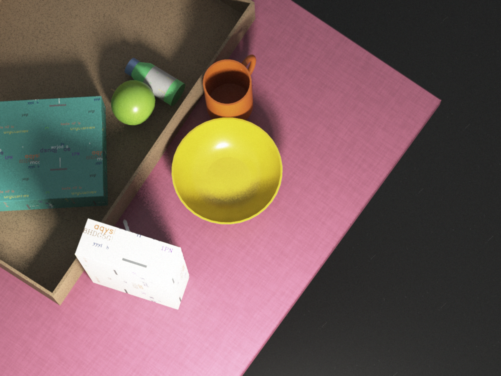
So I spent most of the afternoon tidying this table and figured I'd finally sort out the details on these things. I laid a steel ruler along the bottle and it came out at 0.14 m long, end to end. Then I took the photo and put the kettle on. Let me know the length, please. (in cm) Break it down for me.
Physical size ≈ 14.0 cm (as stated)
So the length is 14.0 cm.
